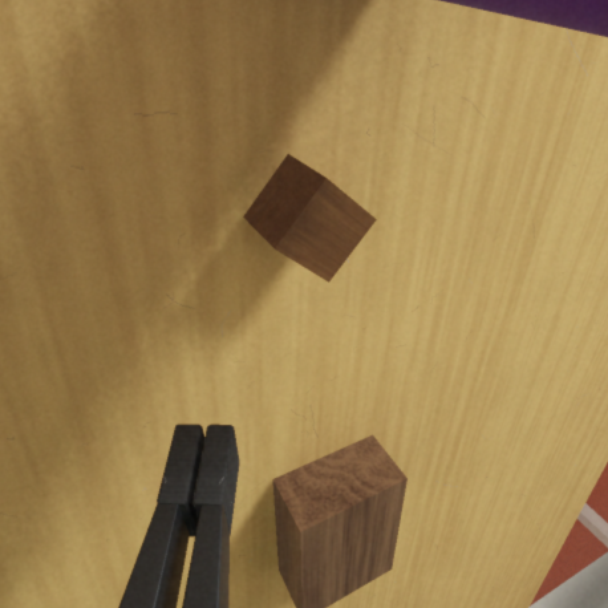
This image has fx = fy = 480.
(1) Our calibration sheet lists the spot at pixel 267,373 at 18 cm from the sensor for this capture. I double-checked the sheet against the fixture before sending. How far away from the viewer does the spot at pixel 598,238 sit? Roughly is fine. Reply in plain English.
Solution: It's 24 cm away.
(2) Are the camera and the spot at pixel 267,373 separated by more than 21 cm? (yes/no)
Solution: No.
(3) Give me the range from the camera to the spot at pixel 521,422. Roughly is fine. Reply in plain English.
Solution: That's 31 cm.
